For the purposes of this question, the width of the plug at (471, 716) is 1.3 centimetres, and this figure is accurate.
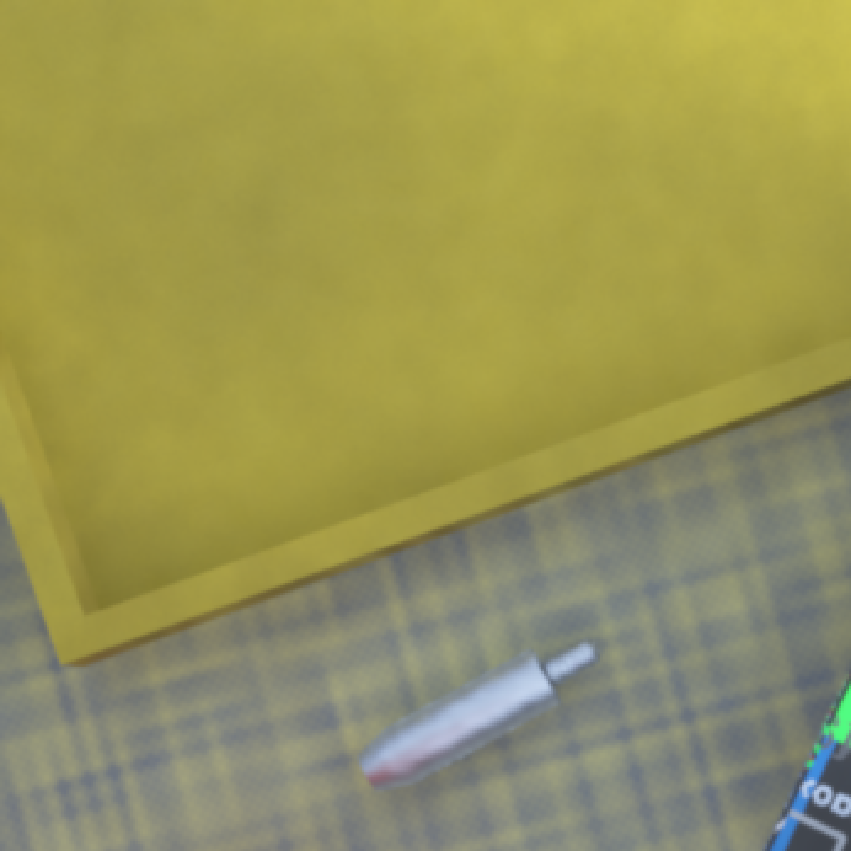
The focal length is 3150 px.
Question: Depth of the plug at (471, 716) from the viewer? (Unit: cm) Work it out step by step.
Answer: Physical size = 1.3 cm (your figure)
Edges: (465, 683), (495, 737)
Size in the image = sqrt((495 - 465)^2 + (737 - 683)^2) = 62 px
Distance from the camera = focal length * physical size / size in the image = 3150 * 1.3 / 62 = 66.0 cm
